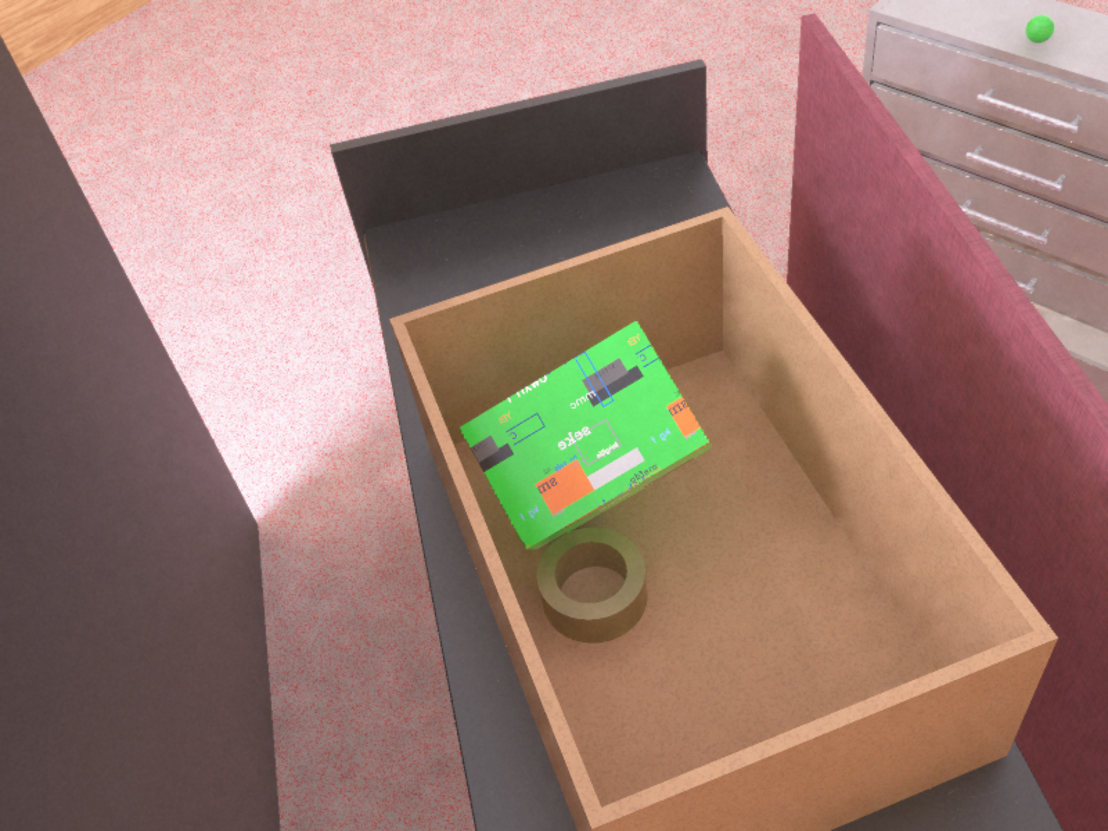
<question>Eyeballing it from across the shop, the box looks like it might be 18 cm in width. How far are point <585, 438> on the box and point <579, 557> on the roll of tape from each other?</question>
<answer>14.6 cm</answer>
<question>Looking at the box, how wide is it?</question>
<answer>15.1 cm</answer>
